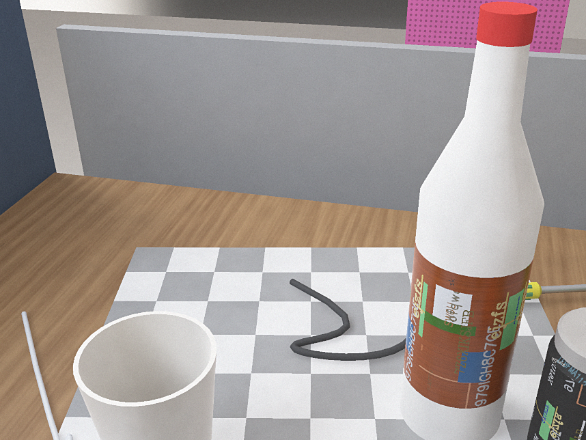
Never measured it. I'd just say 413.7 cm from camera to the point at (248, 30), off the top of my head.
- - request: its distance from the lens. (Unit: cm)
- approximately 471.8 cm
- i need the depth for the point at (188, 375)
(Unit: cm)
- approximately 45.8 cm
